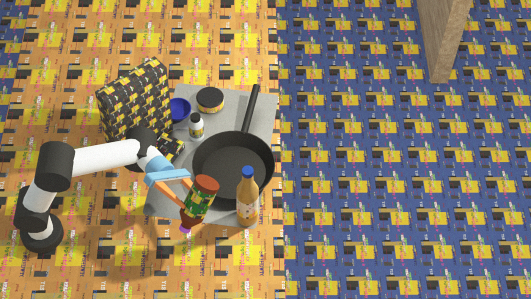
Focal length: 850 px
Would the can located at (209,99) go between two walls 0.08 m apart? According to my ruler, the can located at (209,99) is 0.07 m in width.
Yes.

